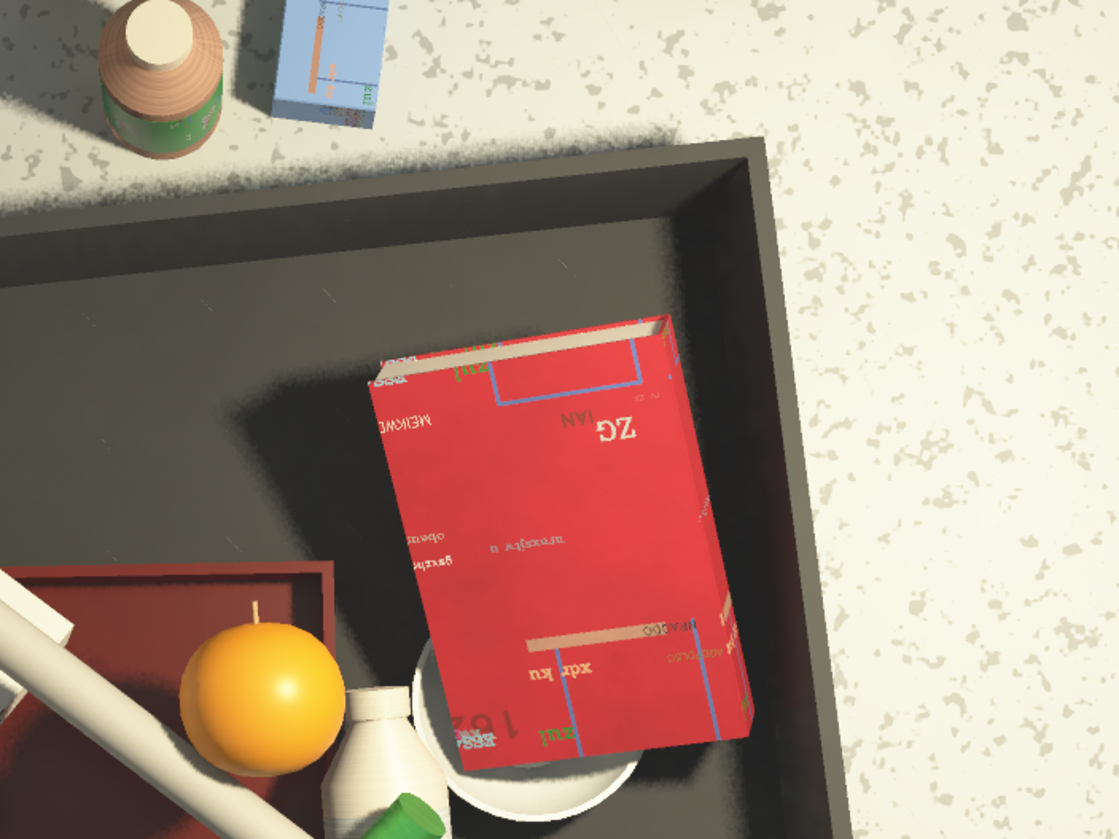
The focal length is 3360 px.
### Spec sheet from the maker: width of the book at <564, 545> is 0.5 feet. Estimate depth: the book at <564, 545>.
5.5 feet

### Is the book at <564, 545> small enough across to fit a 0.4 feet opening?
No

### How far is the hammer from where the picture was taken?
5.4 feet

